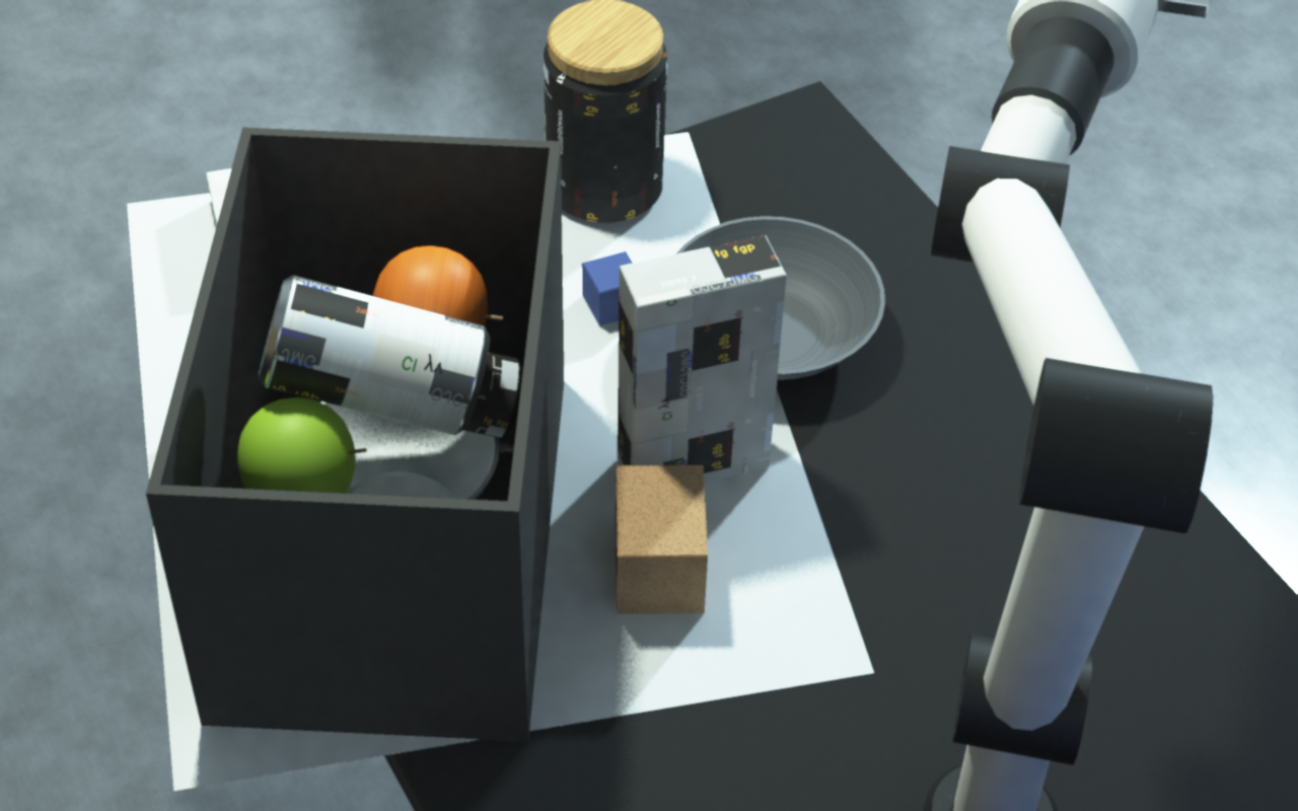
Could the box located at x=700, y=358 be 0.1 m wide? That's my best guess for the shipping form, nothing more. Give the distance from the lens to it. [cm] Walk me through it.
True size ~ 10.3 cm
Endpoints: (619, 357), (778, 359)
Size in the image = sqrt((778 - 619)**2 + (359 - 357)**2) = 159 px
Focal length ~ 2180 px
Depth = focal length * true size / size in the image = 2180 * 10.3 / 159 = 141.2 cm
